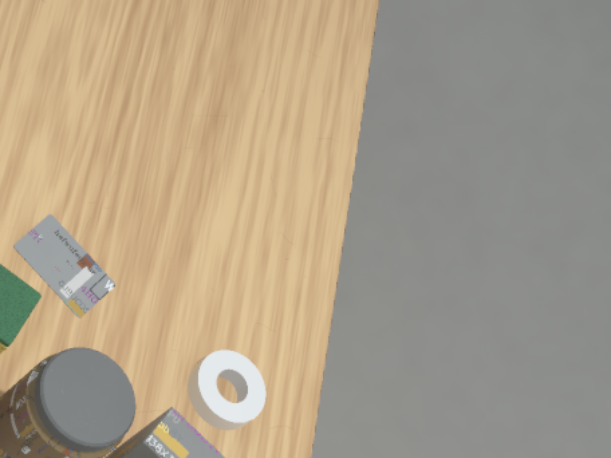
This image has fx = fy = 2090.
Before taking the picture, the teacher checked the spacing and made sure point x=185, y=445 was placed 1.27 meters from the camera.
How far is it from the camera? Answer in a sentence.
It's 1.27 meters away.
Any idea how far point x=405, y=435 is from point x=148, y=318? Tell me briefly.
0.92 meters
